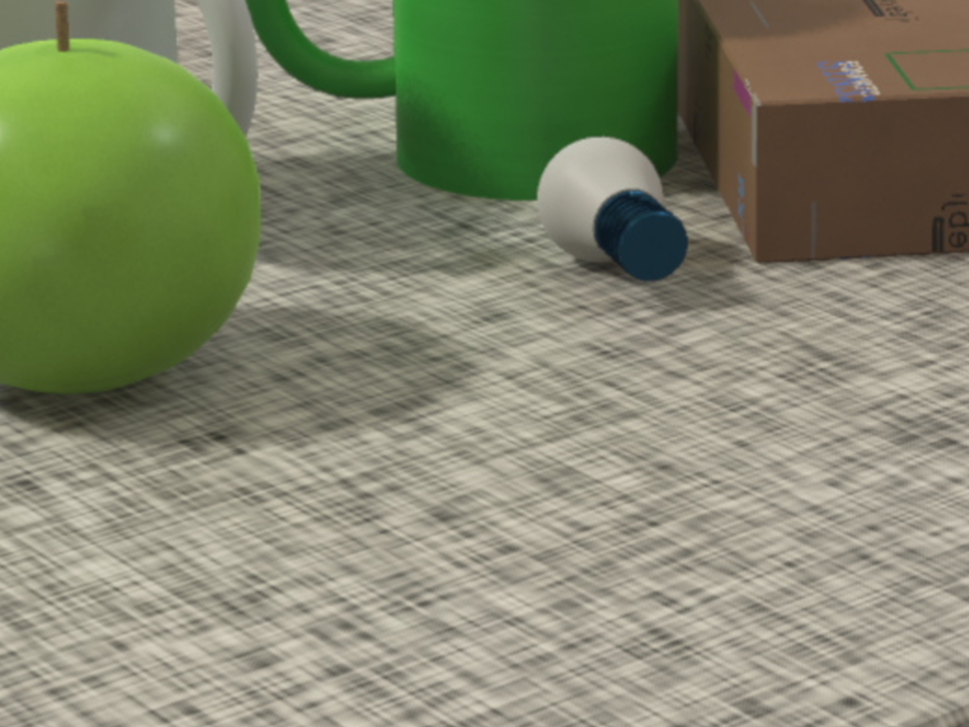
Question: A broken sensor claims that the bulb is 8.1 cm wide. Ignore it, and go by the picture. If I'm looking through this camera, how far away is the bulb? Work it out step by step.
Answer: Physical size ≈ 2.8 cm
Endpoints: (556, 242), (660, 189)
Size in the image = sqrt((660 - 556)^2 + (242 - 189)^2) = 117 px
Focal length ≈ 3340 px
Distance from the camera = focal length * physical size / size in the image = 3340 * 2.8 / 117 = 79.9 cm
